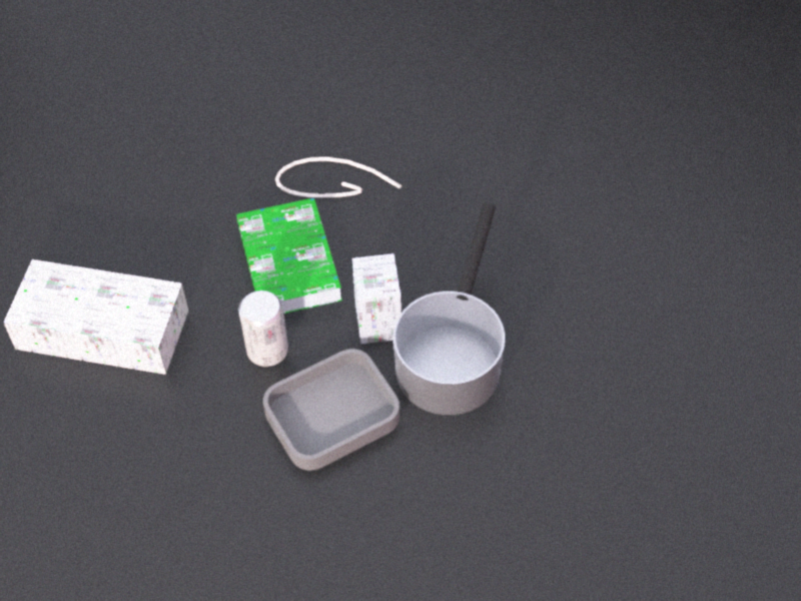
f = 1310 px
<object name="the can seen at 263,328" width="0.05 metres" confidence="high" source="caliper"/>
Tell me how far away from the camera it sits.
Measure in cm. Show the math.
Real span ≈ 5.0 cm (from the question)
Opposite edges: (243, 331), (285, 324)
Span in pixels = √((285 − 243)² + (331 − 324)²) = 43 px
Depth = focal length × real span ÷ span in pixels = 1310 × 5.0 ÷ 43 = 152.3 cm
